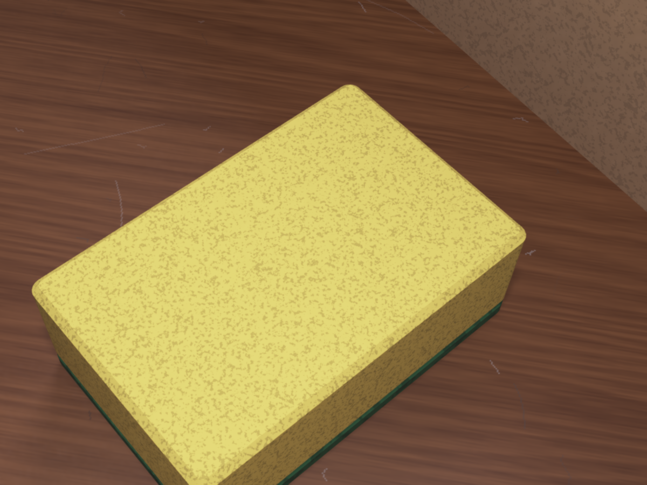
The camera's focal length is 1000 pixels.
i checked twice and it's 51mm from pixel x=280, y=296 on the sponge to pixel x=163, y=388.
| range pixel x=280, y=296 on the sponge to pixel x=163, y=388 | 51mm |
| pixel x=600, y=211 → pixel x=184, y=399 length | 212mm |
